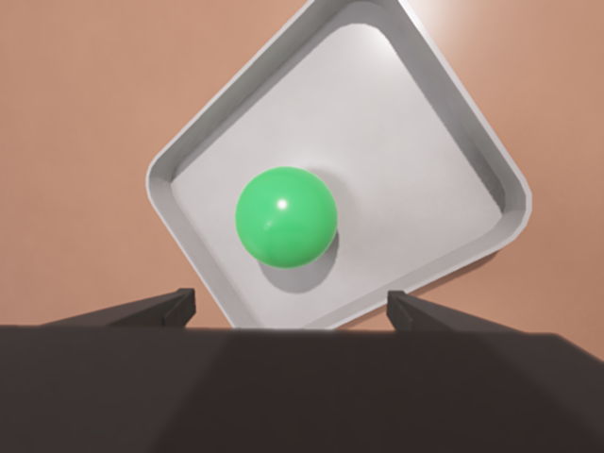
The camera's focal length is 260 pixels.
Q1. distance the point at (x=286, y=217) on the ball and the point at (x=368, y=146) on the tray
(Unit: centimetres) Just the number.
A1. 8.6

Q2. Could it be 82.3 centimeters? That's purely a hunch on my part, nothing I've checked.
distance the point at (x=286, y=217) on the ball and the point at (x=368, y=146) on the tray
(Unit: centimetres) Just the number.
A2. 8.6

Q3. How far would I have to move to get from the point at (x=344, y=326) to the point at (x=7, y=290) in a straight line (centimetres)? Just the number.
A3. 43.2

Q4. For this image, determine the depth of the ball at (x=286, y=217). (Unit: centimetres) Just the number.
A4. 13.7

